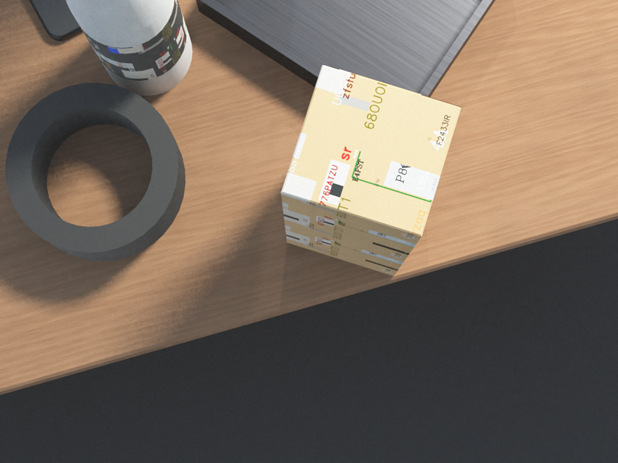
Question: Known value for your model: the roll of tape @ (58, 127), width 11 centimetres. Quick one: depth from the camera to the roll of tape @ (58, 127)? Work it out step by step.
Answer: Physical span ≈ 11.0 cm (given)
Edge pixels: (21, 219), (168, 127)
Span in pixels = √((168 - 21)² + (219 - 127)²) = 173 px
Focal length ≈ 1250 px
Depth = focal length · physical span / span in pixels = 1250 · 11.0 / 173 = 79.5 cm
